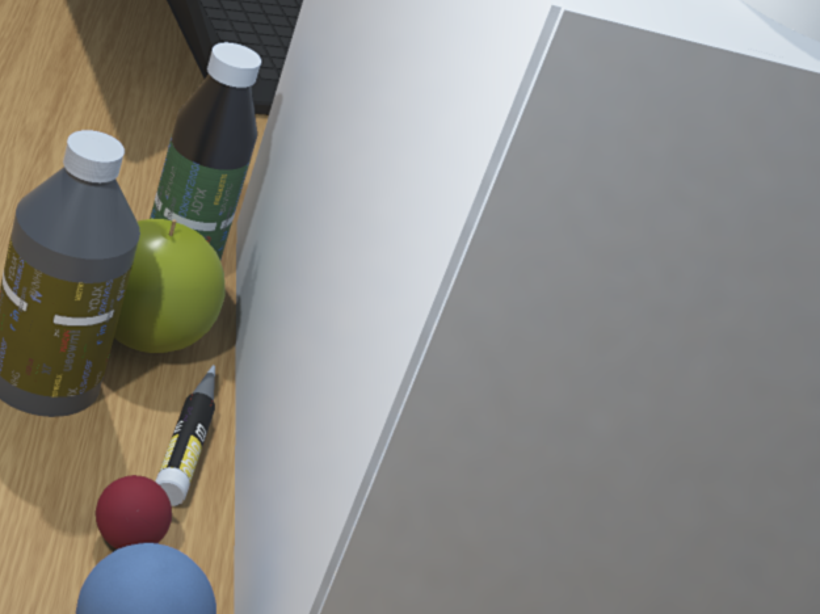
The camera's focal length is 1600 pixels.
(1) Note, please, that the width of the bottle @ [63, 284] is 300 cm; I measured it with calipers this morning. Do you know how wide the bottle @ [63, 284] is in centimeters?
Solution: About 6.6 cm, going by the photo. Is 300 cm a typo?
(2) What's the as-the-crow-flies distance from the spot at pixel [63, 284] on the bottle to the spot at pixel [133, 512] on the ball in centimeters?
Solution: 12.9 cm.
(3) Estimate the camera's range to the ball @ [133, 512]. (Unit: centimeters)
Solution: 81.3 cm.
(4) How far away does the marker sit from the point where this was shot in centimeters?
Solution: 89.3 cm.
